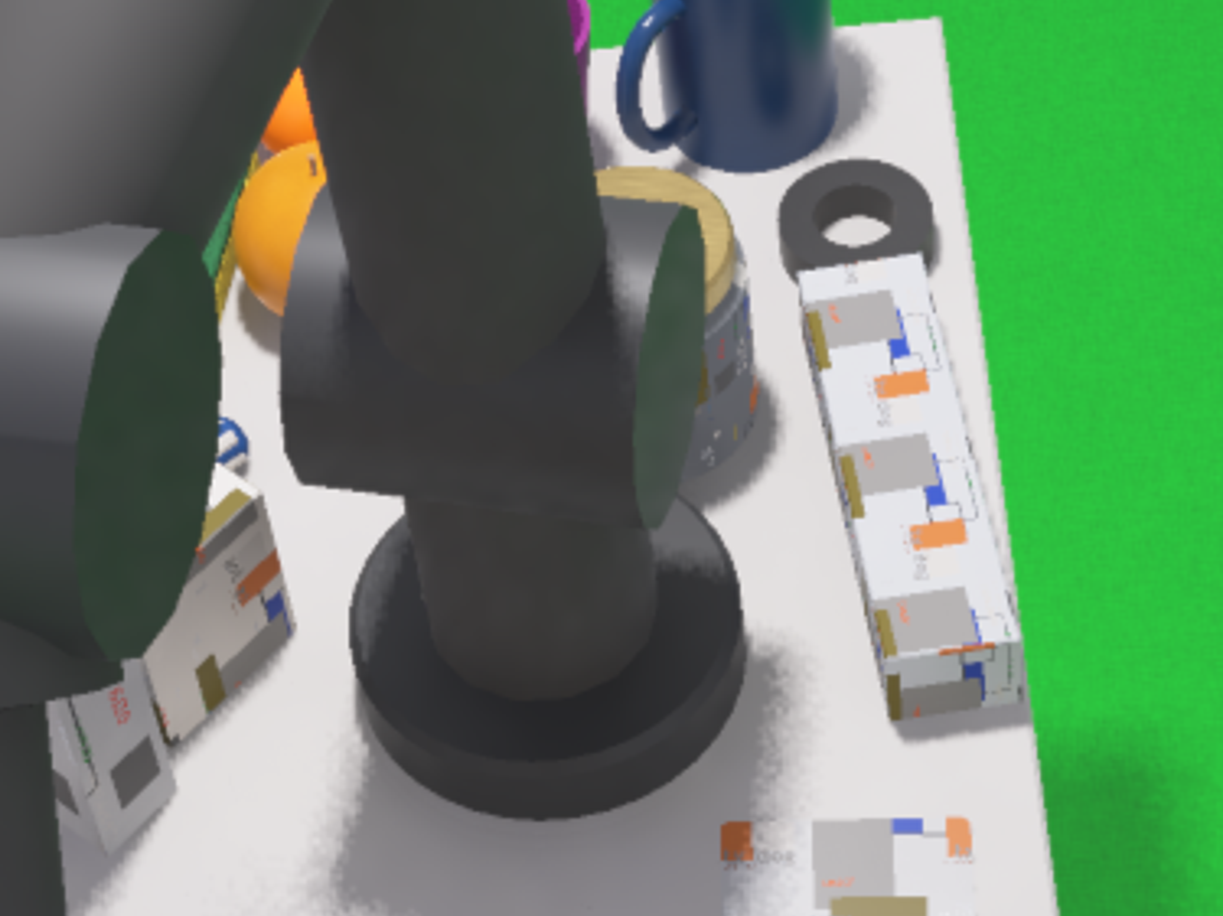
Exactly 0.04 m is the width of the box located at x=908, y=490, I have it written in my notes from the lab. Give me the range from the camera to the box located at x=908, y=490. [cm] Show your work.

Physical span = 4.0 cm, as given
Opposite edges: (842, 502), (976, 471)
Span in the image = √((976 − 842)² + (502 − 471)²) = 138 px
Focal length ≈ 3750 px
Distance = focal length × physical span / span in the image = 3750 × 4.0 / 138 = 108.7 cm
